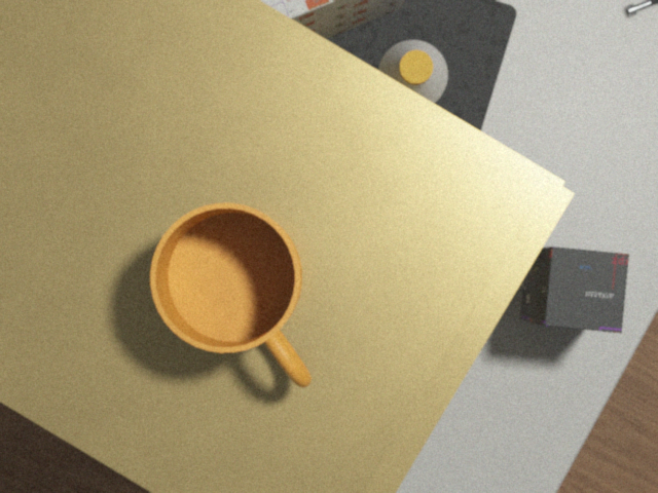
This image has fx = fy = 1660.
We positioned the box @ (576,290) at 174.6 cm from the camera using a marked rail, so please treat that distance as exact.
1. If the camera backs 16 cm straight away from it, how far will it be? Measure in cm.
190.6 cm.
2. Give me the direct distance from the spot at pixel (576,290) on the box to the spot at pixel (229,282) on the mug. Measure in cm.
64.2 cm.
